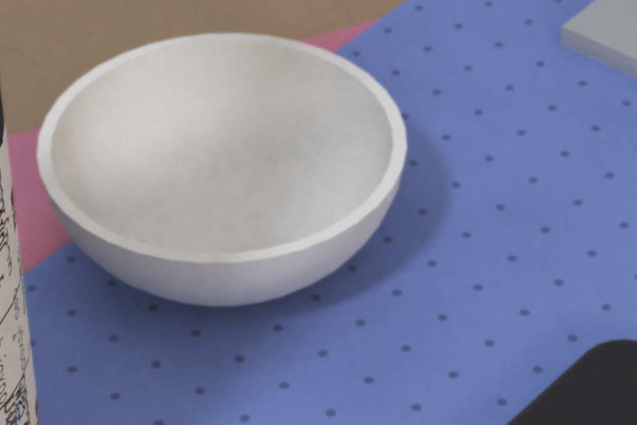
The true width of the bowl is 8.1 cm.
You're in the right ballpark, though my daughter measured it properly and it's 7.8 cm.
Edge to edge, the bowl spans 7.8 cm.
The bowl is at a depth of 54.7 cm.
